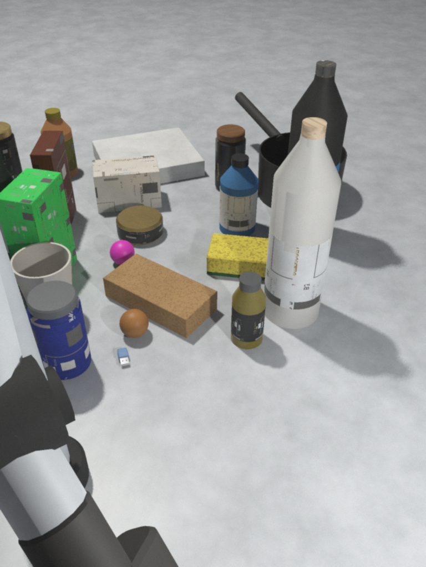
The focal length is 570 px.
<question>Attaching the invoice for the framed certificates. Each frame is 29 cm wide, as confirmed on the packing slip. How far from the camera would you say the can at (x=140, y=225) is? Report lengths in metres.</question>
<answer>1.01</answer>
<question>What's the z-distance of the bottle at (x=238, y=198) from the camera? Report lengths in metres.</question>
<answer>0.987</answer>
